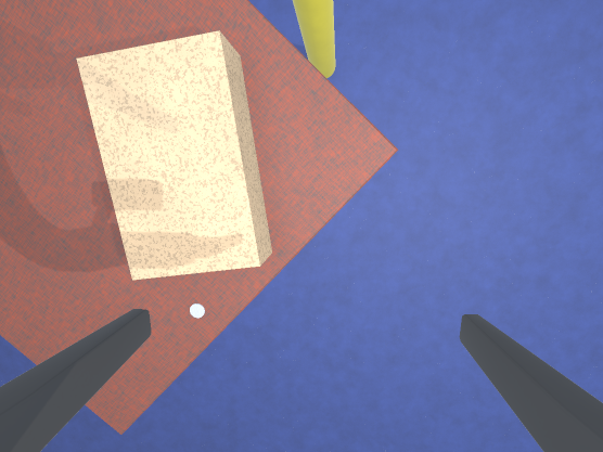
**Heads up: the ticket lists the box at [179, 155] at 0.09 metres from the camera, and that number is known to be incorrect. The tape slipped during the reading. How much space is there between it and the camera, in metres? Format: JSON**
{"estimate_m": 0.35}

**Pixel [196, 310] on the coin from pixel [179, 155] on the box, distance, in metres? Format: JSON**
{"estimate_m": 0.23}

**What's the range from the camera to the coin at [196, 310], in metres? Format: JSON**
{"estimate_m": 0.45}

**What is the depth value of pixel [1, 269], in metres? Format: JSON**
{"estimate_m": 0.48}

